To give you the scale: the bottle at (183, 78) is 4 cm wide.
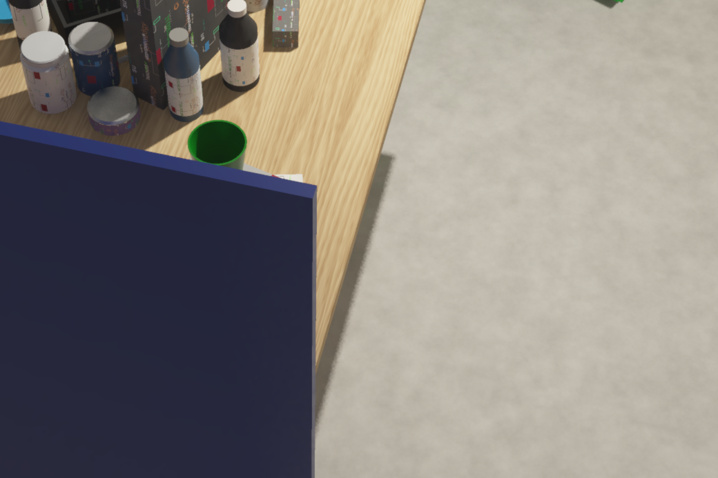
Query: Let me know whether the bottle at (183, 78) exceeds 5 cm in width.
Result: No.
